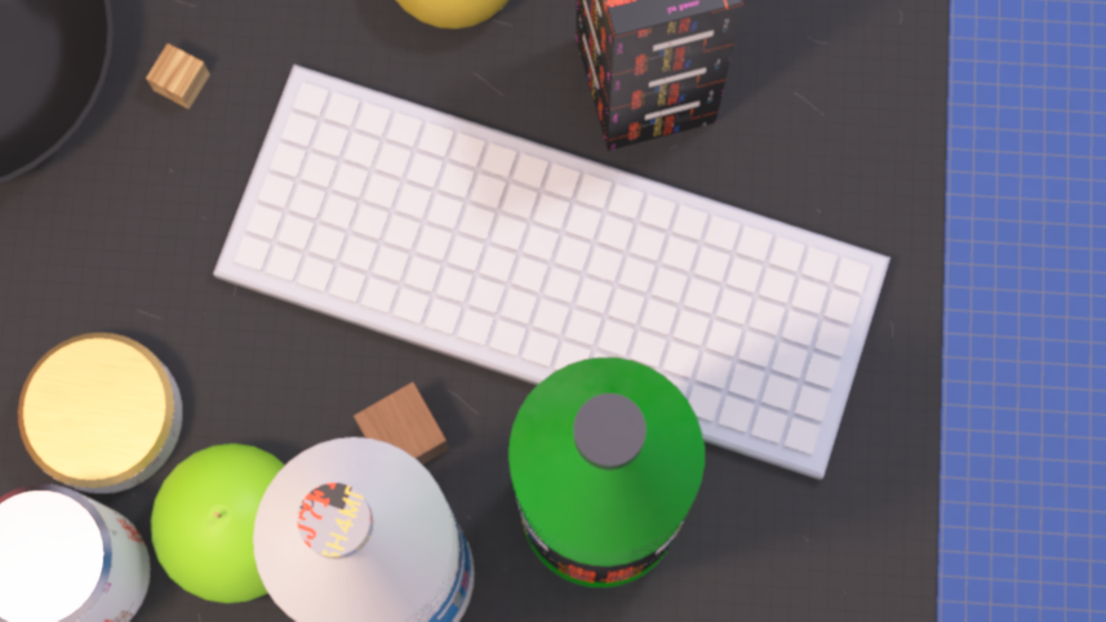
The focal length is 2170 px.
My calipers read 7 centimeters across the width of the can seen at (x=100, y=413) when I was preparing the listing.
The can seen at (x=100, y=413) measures 7 centimeters across.
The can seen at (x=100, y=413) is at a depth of 93.5 centimeters.
